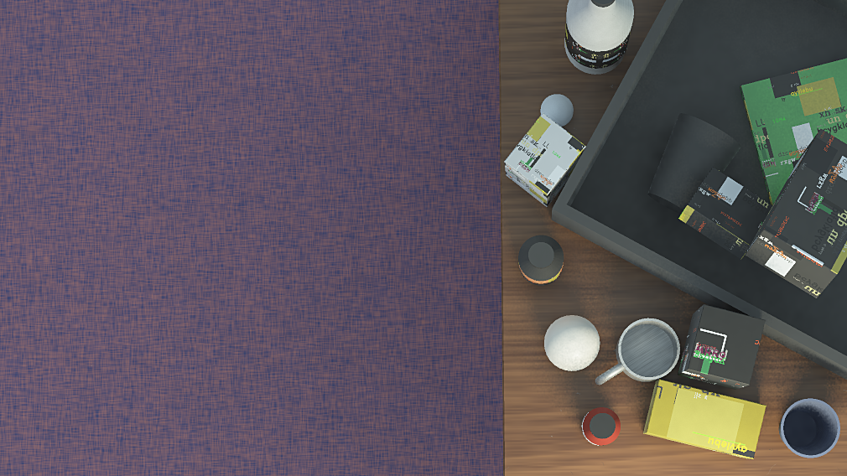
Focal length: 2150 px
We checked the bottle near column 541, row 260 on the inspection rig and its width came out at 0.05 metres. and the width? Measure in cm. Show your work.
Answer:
Actual size = 5.0 cm, as given
There's nothing to calculate: the width is 5.0 cm.
